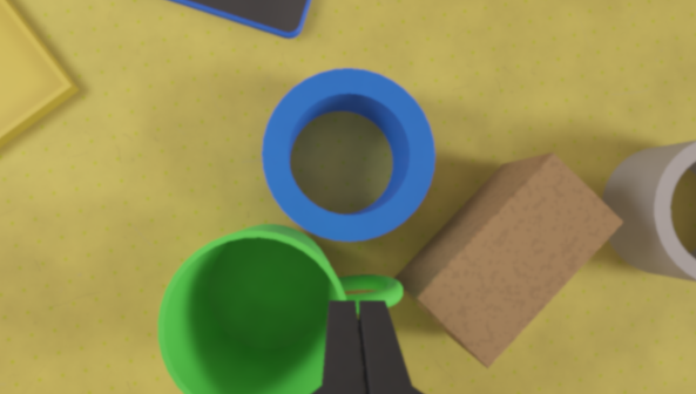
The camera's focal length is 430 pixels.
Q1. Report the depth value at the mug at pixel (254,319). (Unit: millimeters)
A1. 299 mm.

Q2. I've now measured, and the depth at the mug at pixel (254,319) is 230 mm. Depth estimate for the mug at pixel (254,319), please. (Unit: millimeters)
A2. 230 mm.

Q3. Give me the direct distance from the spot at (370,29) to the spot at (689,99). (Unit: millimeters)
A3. 192 mm.

